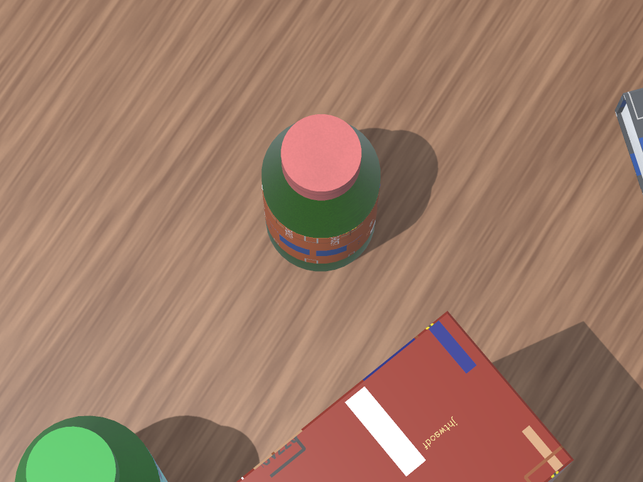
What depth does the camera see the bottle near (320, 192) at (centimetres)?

Approximately 74 centimeters.

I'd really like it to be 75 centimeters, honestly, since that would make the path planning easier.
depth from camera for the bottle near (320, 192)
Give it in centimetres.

Approximately 74 centimeters.

